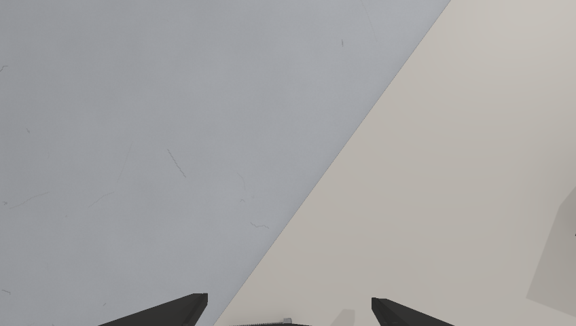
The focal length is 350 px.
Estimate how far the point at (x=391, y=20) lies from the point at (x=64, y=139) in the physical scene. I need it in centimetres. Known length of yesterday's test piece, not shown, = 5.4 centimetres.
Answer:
17.7 centimeters.
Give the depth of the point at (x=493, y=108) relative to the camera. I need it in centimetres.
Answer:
17.2 centimeters.
